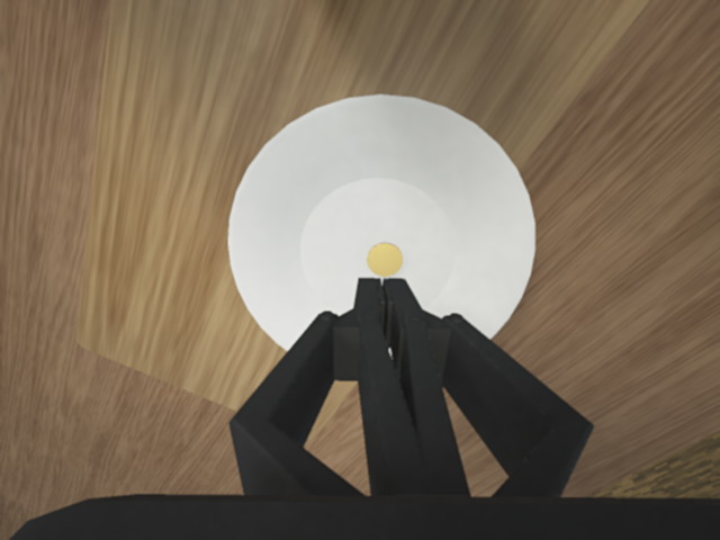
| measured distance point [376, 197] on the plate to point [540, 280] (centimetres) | 13.4 |
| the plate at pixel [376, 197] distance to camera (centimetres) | 17.5 |
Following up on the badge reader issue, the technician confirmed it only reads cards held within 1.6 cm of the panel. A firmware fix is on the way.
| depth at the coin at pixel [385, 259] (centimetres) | 19 |
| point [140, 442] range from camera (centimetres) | 30.9 |
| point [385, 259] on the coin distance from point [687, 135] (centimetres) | 18.6 |
